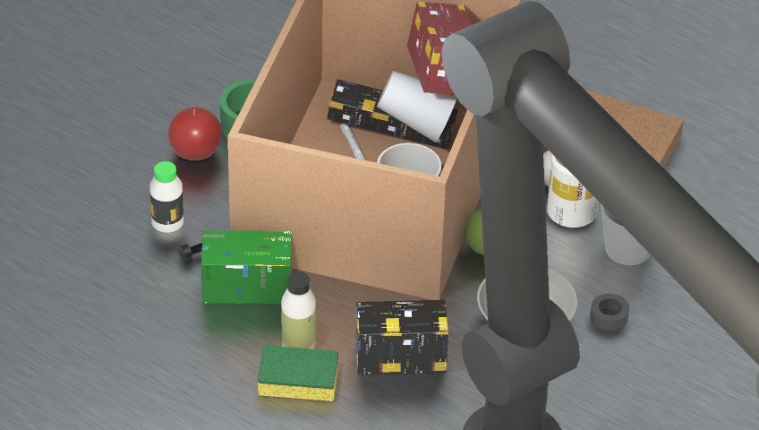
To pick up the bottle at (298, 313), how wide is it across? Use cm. Roughly 4 cm
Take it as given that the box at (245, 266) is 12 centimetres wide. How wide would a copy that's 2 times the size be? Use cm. 24 cm
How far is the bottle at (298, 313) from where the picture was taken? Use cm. Roughly 339 cm
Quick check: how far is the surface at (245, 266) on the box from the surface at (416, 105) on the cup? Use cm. Roughly 37 cm
